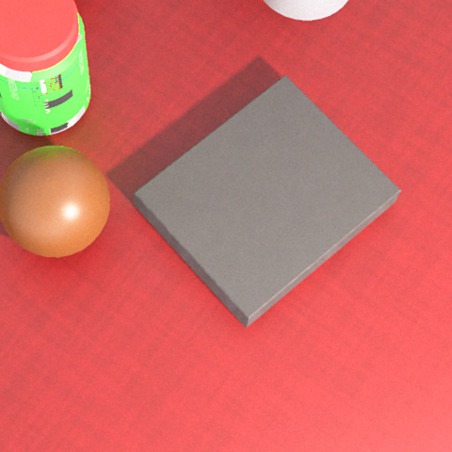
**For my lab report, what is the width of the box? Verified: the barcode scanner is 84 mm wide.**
It's about 128 mm across.

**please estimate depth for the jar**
It's about 629 mm away.

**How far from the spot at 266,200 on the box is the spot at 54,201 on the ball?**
134 mm

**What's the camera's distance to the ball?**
That's 632 mm.

